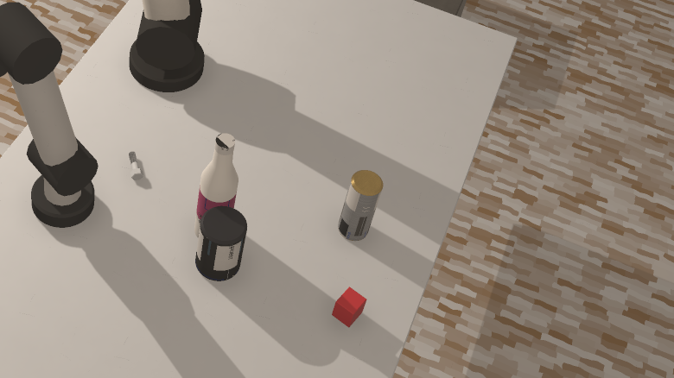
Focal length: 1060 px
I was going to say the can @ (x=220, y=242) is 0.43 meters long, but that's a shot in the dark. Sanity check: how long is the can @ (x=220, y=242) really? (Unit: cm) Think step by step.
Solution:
Distance from the camera ≈ 168.3 cm
Opposite edges: (214, 279), (227, 206)
Size in the image = √((227 − 214)² + (279 − 206)²) = 74 px
Actual size = distance from the camera × size in the image ÷ focal length = 168.3 × 74 ÷ 1060 = 11.7 cm
